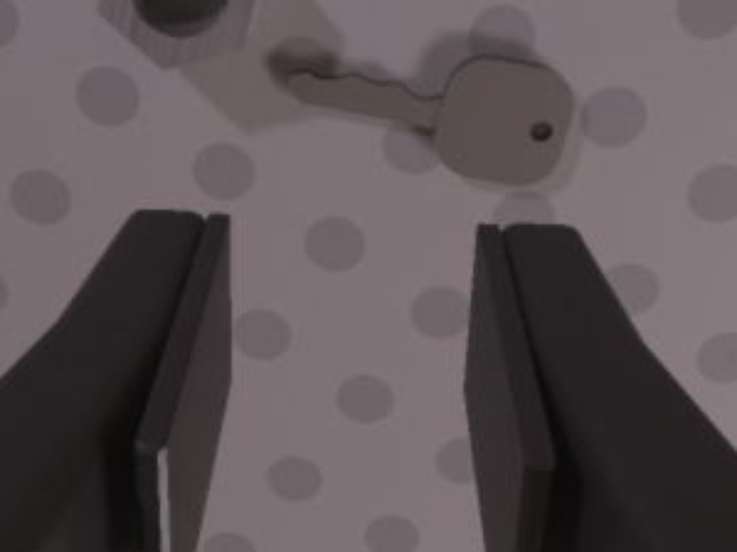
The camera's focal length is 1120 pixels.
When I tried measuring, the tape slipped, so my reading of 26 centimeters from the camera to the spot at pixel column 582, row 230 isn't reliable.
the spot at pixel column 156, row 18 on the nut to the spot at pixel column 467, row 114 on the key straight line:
5.8 centimeters
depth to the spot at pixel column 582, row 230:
21.6 centimeters
